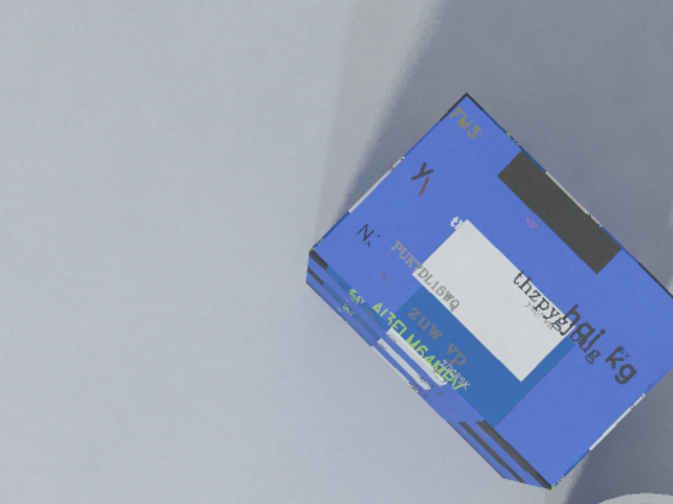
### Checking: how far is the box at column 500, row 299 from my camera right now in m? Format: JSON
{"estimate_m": 0.81}

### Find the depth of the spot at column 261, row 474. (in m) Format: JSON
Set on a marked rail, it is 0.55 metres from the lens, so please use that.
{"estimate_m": 0.55}

